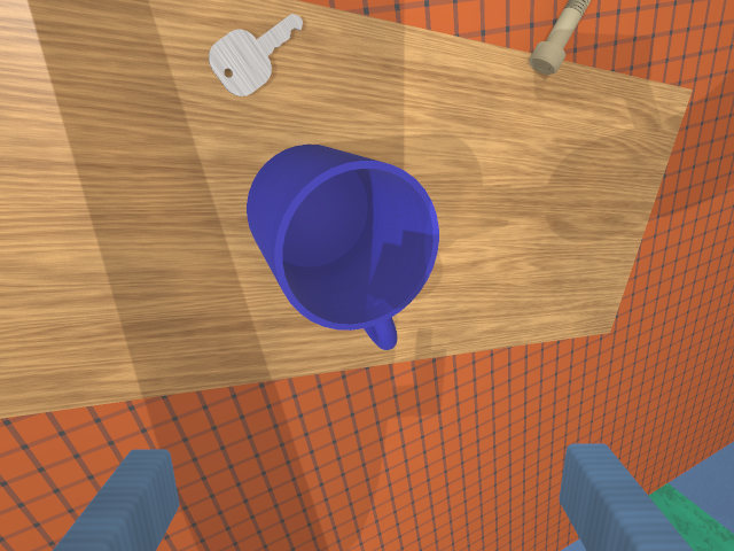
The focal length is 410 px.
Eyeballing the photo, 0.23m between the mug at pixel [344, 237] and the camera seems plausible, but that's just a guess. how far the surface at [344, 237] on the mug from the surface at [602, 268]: about 0.24m
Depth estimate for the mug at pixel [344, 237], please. about 0.25m
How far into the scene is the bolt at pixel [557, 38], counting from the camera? about 0.24m
